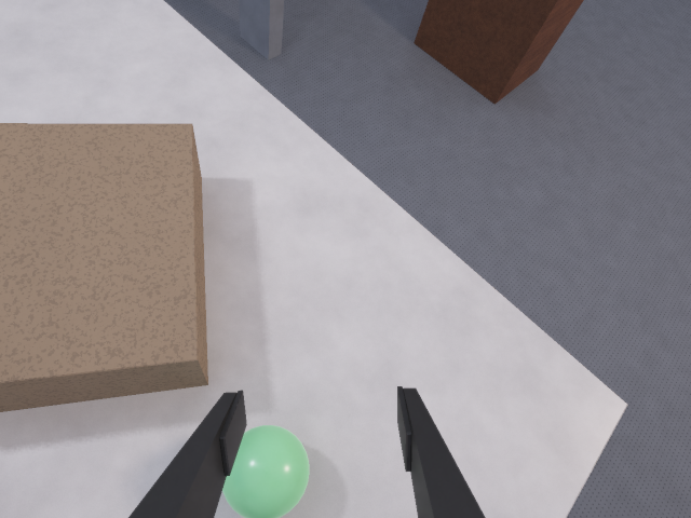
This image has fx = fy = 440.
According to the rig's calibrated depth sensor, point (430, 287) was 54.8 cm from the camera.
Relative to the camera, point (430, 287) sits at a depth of 54.8 cm.
